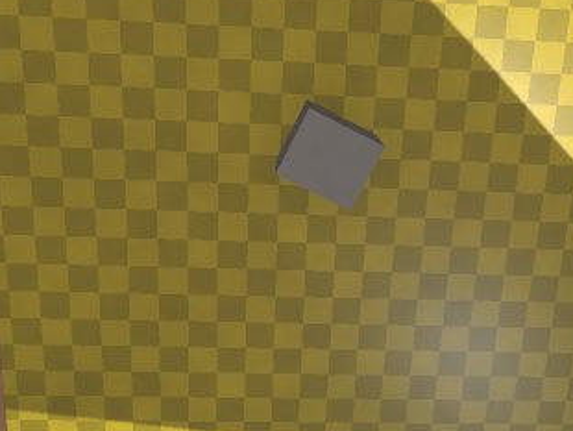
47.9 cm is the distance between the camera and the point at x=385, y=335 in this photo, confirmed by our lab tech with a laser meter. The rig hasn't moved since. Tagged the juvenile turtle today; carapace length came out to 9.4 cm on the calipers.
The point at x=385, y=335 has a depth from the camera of 47.9 cm.
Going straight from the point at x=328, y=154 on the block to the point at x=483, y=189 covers 11.7 cm.
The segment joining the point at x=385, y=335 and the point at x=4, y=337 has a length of 25.9 cm.
